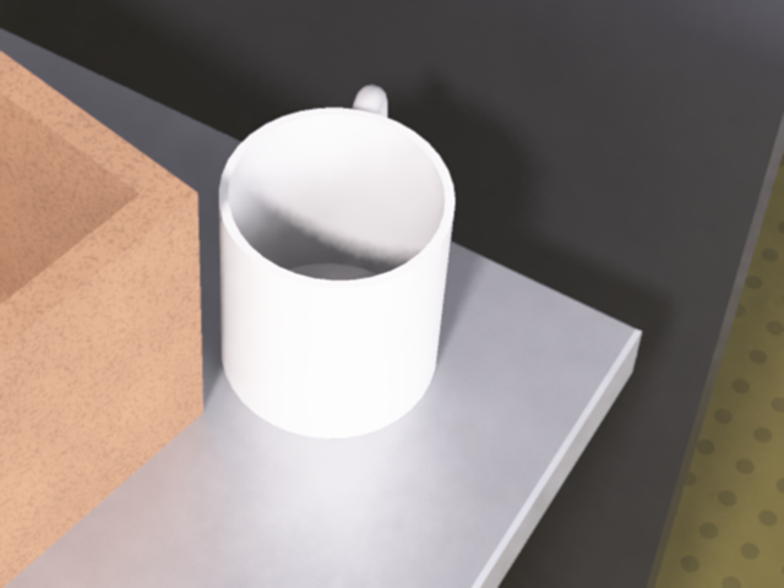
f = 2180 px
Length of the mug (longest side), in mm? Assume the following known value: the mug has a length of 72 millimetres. 72 millimetres
